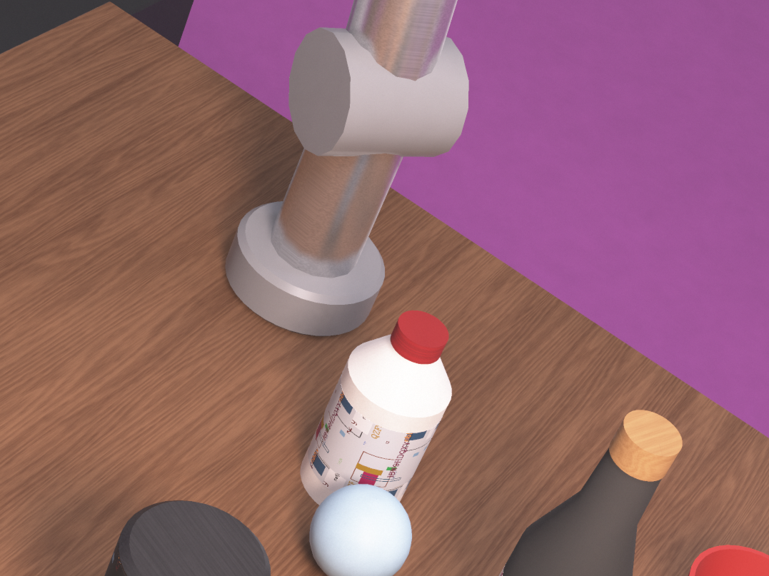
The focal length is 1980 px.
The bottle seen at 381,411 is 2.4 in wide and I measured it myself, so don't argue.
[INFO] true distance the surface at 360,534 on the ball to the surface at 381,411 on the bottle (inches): 2.8
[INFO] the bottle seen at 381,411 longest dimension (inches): 4.3
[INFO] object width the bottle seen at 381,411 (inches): 2.4
